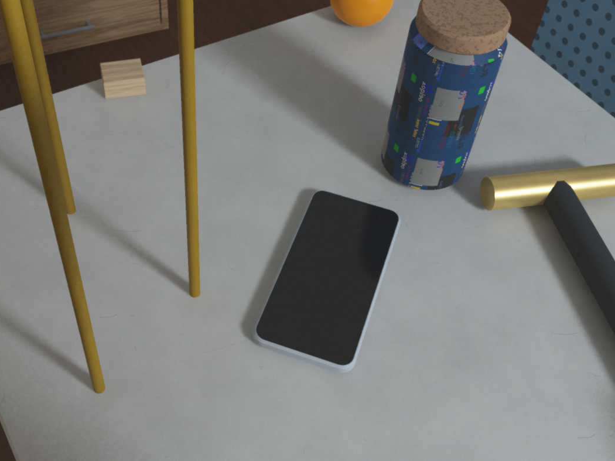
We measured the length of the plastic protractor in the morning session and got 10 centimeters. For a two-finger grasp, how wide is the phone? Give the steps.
Depth ≈ 56.1 cm
Edge pixels: (281, 263), (376, 295)
Apparent size = √((376 - 281)² + (295 - 263)²) = 100 px
Focal length ≈ 780 px
Actual size = depth · apparent size / focal length = 56.1 · 100 / 780 = 7.2 cm
